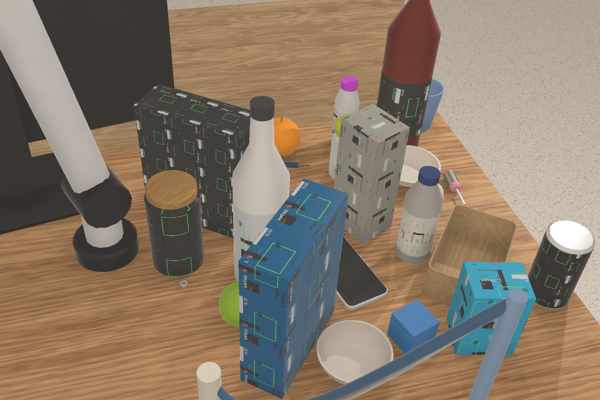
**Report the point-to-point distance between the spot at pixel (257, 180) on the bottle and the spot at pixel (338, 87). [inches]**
That's roughly 29.8 inches.

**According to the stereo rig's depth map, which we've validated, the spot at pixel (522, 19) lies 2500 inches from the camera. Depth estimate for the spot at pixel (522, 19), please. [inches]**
It looks closer to 150.4 inches, so I'd double-check that 2500 inches.

